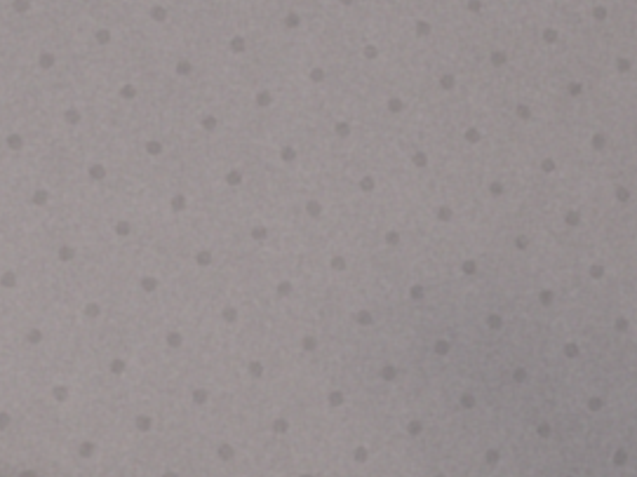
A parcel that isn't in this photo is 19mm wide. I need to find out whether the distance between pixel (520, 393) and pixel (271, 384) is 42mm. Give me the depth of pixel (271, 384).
205mm
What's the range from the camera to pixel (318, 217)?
208mm
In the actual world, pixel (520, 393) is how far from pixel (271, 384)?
44mm
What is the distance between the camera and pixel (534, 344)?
213mm
